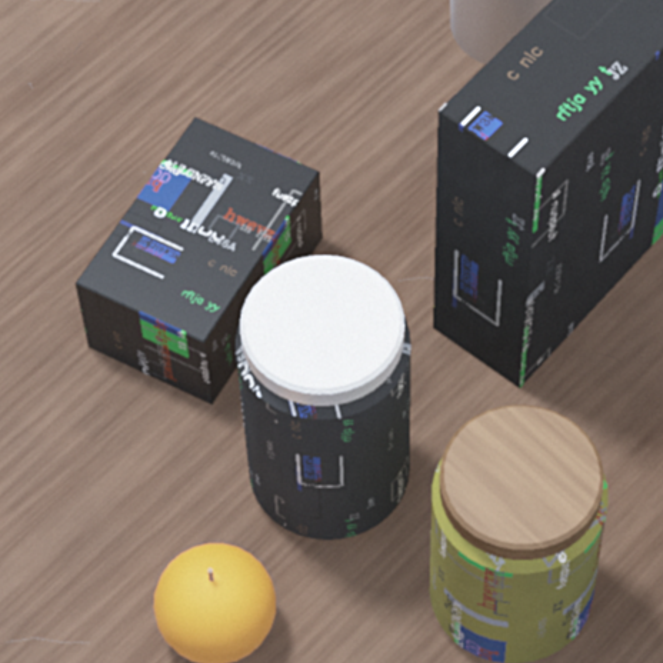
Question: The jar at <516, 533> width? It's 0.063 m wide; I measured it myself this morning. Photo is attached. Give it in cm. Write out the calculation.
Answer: Physical size ≈ 6.3 cm (given)
There's nothing to calculate: the width is 6.3 cm.
